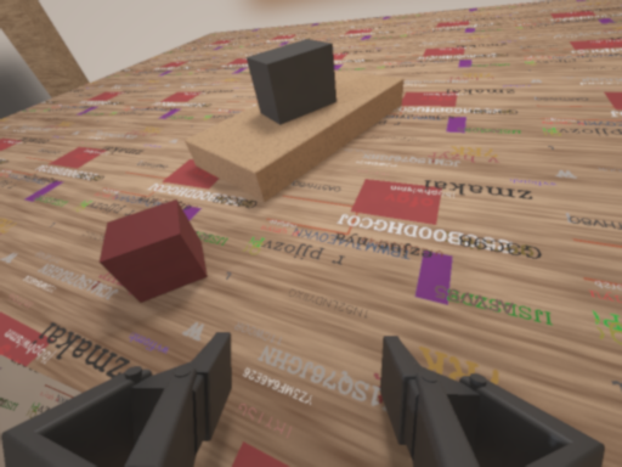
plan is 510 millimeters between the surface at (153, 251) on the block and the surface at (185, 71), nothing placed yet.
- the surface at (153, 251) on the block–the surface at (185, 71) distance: 586 millimeters
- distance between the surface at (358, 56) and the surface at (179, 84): 329 millimeters
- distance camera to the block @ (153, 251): 156 millimeters
